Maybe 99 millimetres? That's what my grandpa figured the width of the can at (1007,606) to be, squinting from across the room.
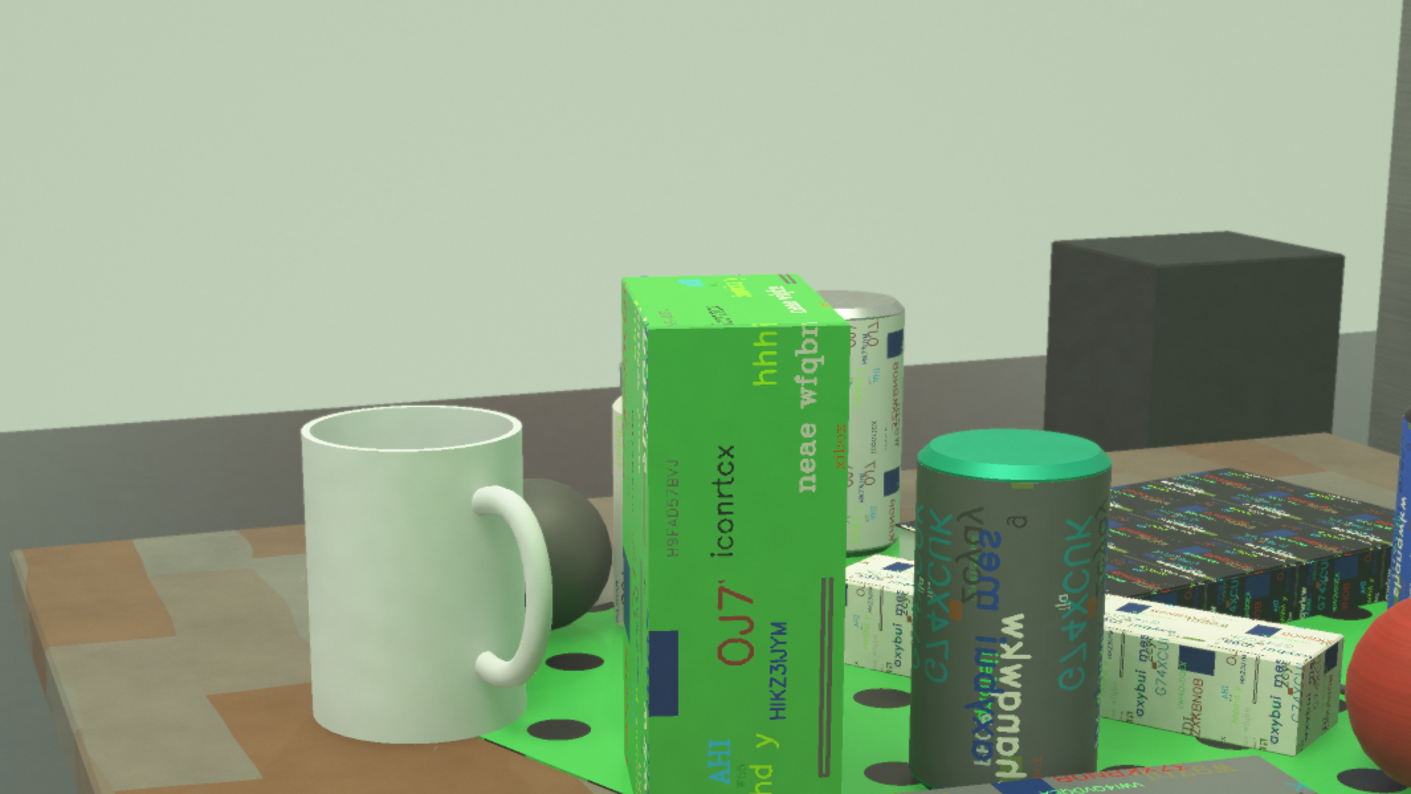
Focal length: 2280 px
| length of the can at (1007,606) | 122 millimetres |
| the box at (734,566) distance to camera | 717 millimetres |
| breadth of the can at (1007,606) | 65 millimetres |
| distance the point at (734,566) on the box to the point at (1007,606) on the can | 107 millimetres |
